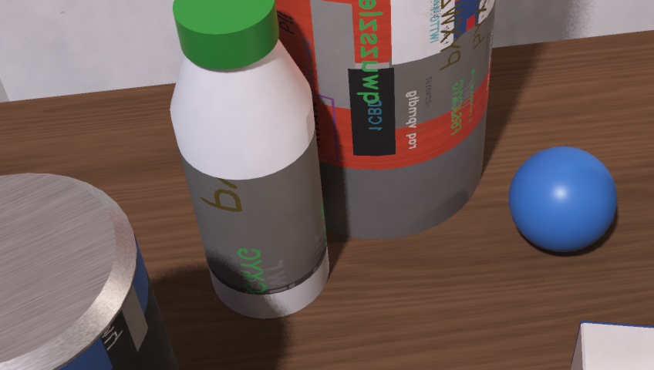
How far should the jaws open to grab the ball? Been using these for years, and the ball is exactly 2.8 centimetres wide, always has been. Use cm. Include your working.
Actual span ≈ 2.8 cm (your figure)
There's nothing to calculate: the width is 2.8 cm.
